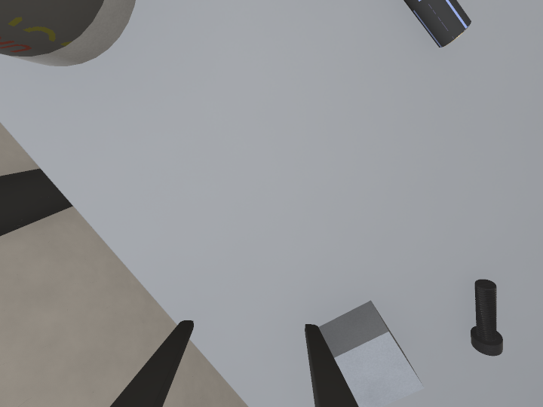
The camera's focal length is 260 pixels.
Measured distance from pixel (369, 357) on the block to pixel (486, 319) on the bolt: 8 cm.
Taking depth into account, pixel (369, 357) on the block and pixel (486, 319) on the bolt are 8 cm apart.
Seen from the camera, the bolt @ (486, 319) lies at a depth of 16 cm.
